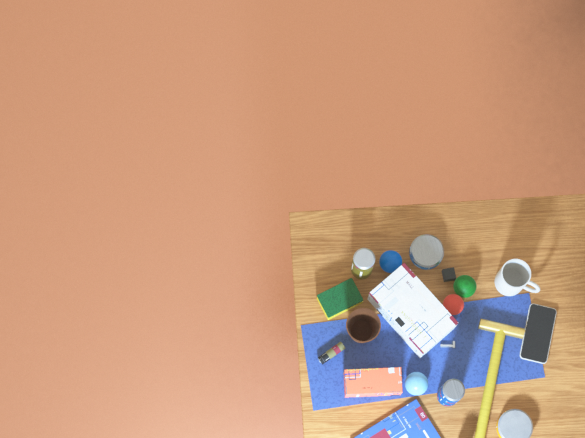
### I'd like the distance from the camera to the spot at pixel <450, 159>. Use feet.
13.9 ft.

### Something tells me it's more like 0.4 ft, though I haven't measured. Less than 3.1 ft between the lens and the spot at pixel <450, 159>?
no

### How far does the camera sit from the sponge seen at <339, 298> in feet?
It's about 10.6 ft away.

